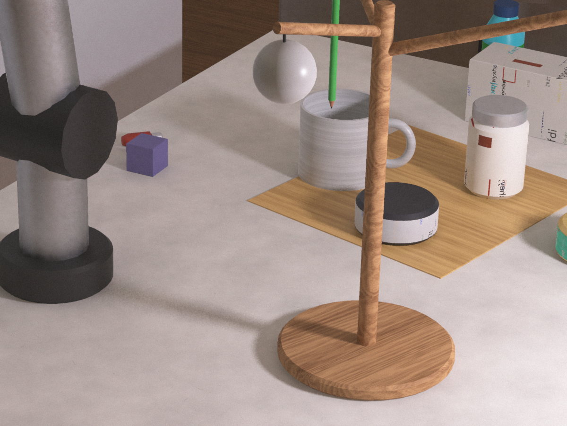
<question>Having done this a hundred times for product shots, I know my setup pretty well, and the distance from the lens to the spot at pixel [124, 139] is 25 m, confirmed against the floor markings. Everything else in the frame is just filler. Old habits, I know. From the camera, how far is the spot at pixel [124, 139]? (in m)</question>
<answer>I think there's been a mix-up: it looks like 1.96 m, not 25 m.</answer>
